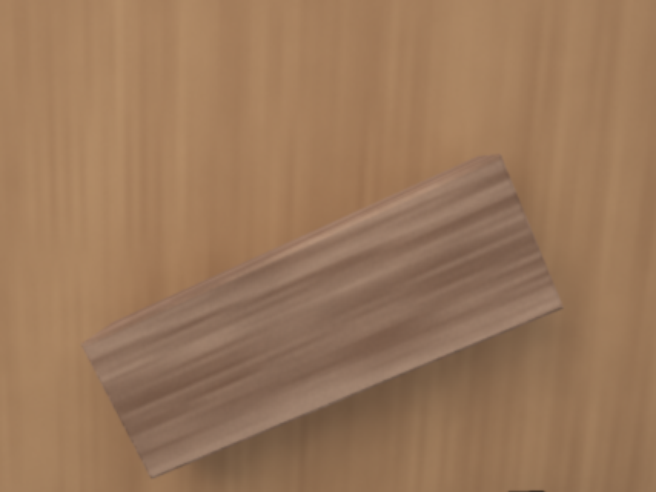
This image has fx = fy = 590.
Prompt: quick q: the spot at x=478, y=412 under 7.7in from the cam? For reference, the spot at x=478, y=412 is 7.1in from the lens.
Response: yes

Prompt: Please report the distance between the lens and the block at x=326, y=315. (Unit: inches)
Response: 5.9

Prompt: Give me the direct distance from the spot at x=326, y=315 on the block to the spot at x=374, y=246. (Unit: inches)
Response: 0.8

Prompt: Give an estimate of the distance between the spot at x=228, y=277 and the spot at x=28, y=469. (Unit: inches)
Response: 4

